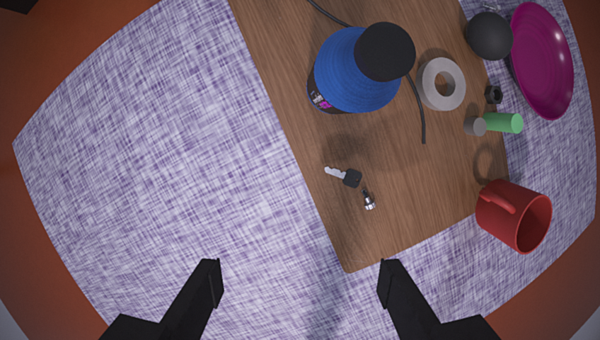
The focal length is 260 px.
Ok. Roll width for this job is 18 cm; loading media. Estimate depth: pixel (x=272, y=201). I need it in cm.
approx. 31.7 cm
